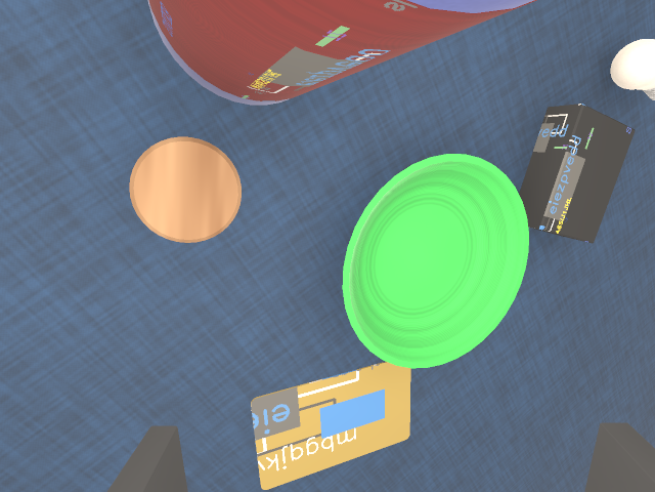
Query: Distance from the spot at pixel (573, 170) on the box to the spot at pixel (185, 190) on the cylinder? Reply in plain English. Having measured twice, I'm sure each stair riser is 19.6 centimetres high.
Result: Straight-line distance, the spot at pixel (185, 190) on the cylinder to the spot at pixel (573, 170) on the box: 18.2 centimetres.
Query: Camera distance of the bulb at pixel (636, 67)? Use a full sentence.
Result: The camera sees the bulb at pixel (636, 67) at a depth of 18.9 centimetres.
